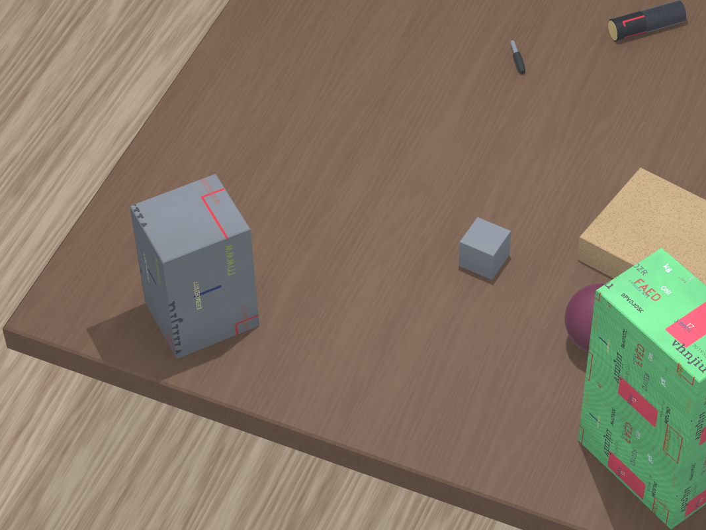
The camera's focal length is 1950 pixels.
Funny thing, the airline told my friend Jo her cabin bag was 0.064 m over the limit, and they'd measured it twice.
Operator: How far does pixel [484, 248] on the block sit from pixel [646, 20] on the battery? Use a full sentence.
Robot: In the real scene, pixel [646, 20] on the battery and pixel [484, 248] on the block are separated by 0.33 m, point to point.
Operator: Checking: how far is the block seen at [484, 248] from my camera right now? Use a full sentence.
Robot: The distance between the lens and the block seen at [484, 248] is 1.6 m.
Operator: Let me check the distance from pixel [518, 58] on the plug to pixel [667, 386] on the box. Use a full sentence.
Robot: Taking depth into account, pixel [518, 58] on the plug and pixel [667, 386] on the box are 0.51 m apart.
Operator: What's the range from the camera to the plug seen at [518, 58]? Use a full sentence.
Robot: The distance between the lens and the plug seen at [518, 58] is 1.78 m.
